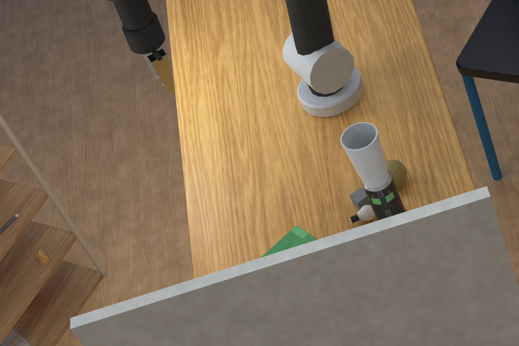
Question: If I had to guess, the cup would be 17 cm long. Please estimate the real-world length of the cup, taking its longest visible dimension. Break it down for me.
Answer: Distance ~ 217.9 cm
Edge pixels: (352, 124), (385, 182)
Apparent size = sqrt((385 - 352)**2 + (182 - 124)**2) = 67 px
Focal length ~ 1270 px
Real size = distance * apparent size / focal length = 217.9 * 67 / 1270 = 11.5 cm
